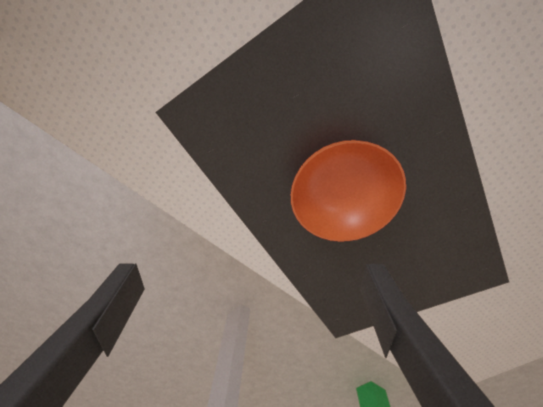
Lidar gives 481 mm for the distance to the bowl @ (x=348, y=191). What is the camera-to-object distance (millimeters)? 481 mm
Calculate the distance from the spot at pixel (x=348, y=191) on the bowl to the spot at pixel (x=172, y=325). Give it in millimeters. 2178 mm
